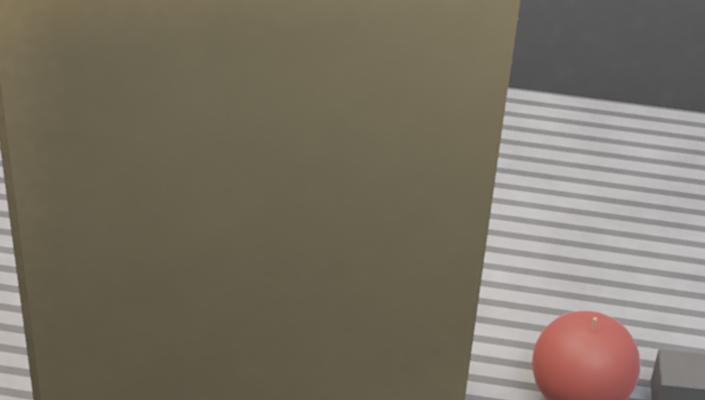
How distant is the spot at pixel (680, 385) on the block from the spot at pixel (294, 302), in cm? 45.7
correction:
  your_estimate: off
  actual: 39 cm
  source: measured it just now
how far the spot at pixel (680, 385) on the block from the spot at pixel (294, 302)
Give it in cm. 39
